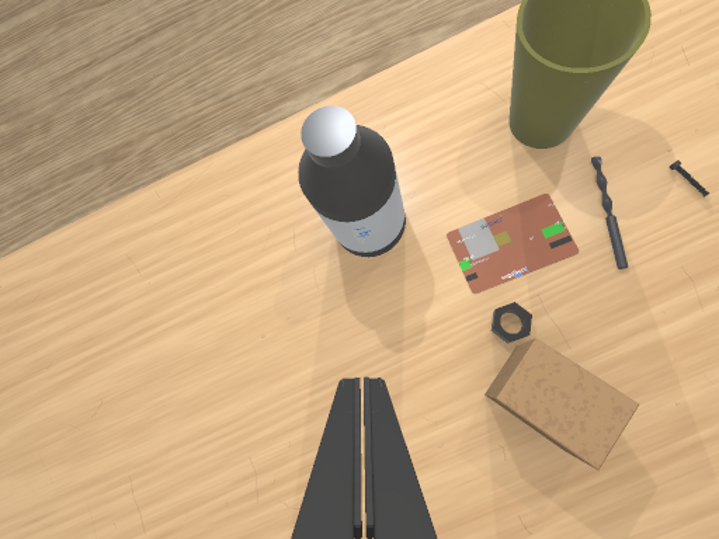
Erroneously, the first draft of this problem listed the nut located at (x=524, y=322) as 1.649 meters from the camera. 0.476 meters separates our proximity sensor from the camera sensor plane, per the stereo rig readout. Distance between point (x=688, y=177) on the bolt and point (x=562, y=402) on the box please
0.209 meters
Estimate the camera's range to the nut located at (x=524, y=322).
0.321 meters
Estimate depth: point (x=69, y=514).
0.358 meters
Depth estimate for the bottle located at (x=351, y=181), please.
0.254 meters
